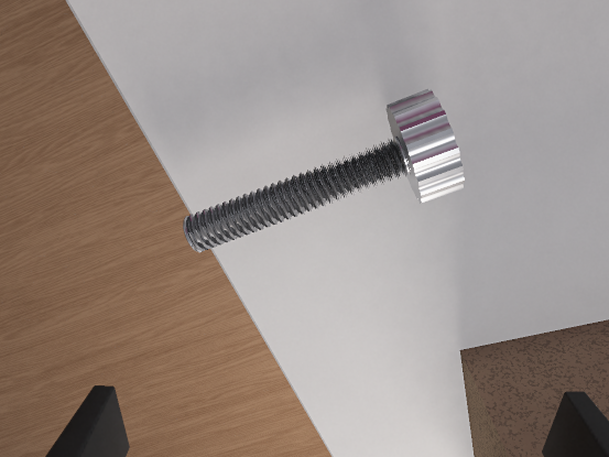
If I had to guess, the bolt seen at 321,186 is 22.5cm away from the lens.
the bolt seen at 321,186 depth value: 20.7cm
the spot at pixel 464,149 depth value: 23.2cm
